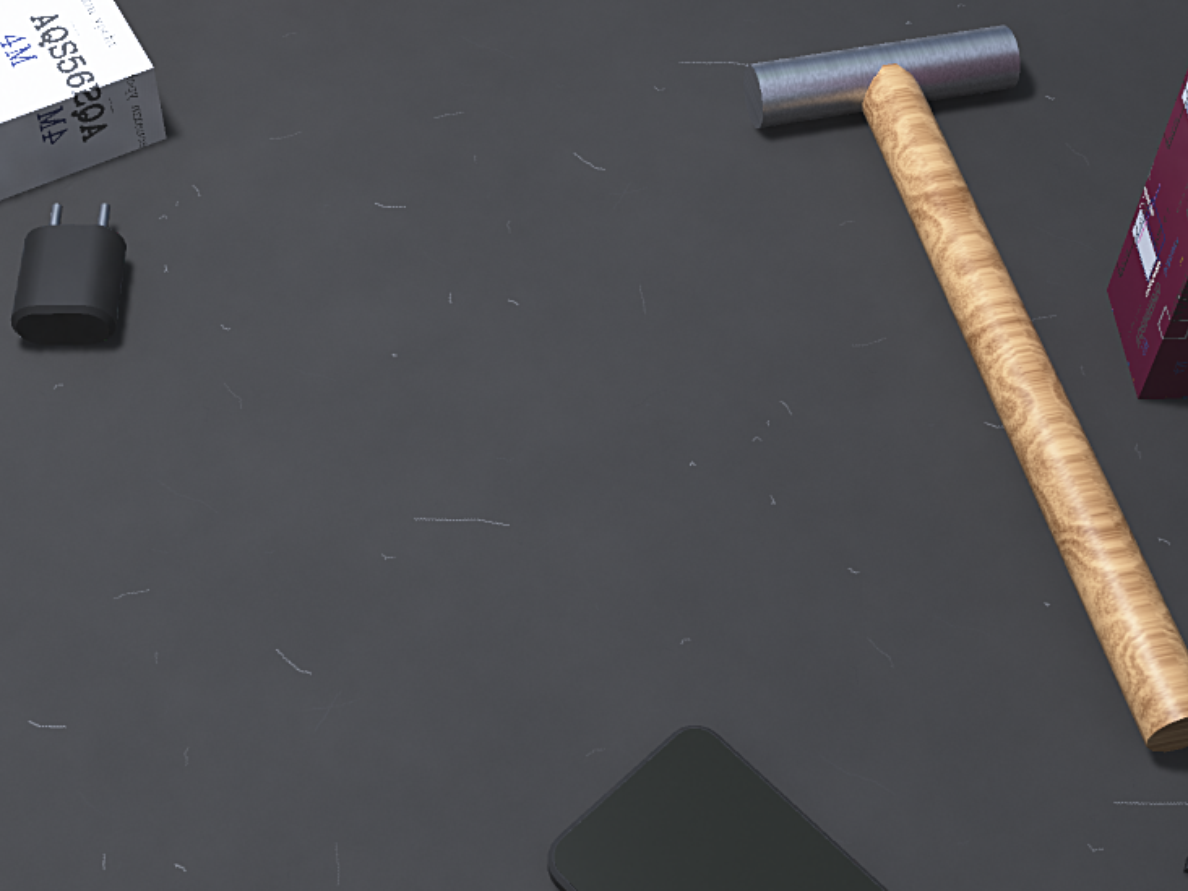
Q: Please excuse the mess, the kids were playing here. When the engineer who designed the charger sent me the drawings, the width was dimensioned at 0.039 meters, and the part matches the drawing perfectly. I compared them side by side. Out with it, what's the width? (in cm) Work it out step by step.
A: Physical size = 3.9 cm (as stated)
So the width is 3.9 cm.
